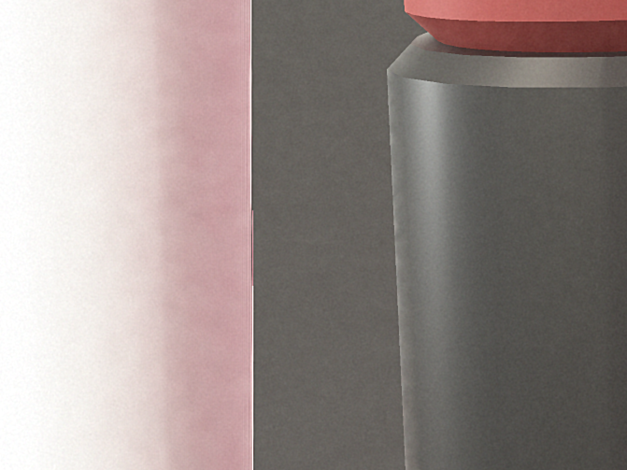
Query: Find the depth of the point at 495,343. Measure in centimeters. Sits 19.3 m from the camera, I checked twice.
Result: Roughly 19.3 cm. The 19.3 m figure must have the wrong number or unit.
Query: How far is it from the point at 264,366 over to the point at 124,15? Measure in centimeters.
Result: Approximately 103 cm.
